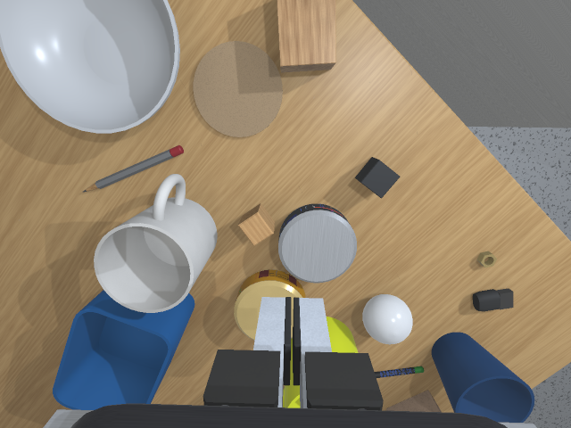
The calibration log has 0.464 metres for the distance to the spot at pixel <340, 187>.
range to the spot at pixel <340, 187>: 0.464 metres.
